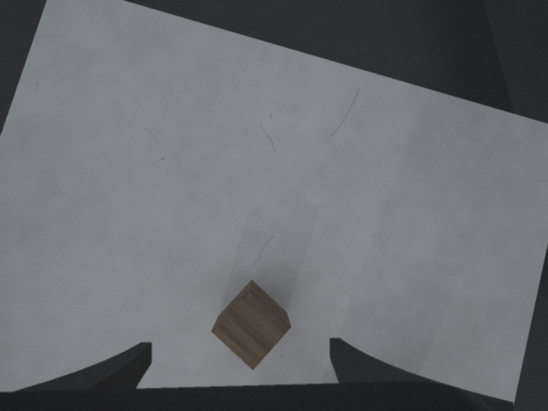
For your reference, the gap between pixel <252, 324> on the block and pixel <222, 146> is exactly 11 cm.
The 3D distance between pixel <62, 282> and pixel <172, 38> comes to 17 cm.
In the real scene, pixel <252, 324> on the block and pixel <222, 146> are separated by 11 cm, point to point.
